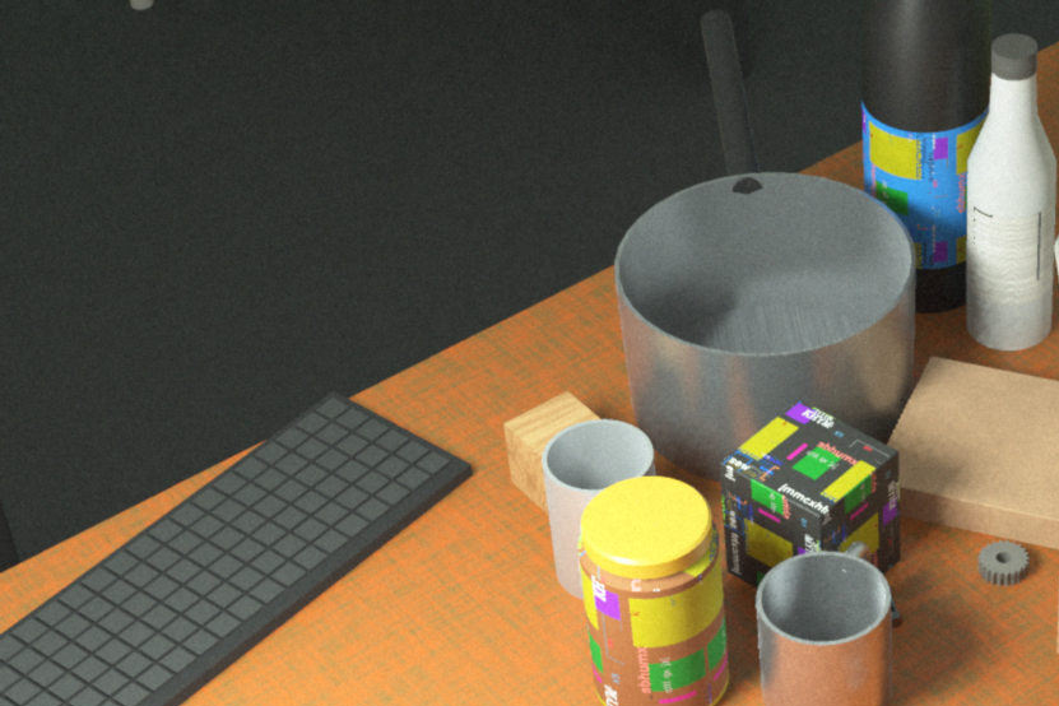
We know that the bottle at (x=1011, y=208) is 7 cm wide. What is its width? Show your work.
Physical size = 7.0 cm (from the question)
No estimate is needed, so the answer is 7.0 cm.
